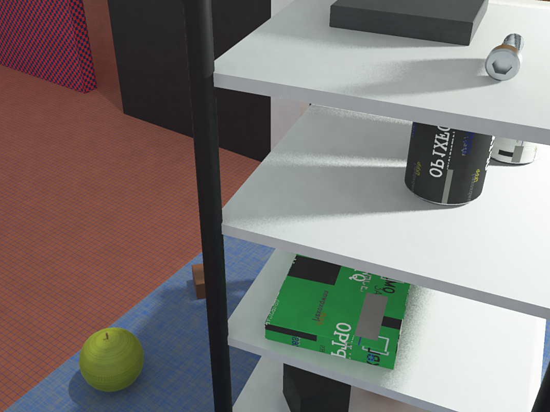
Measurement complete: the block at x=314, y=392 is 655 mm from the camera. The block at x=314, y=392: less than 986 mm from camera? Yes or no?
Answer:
yes
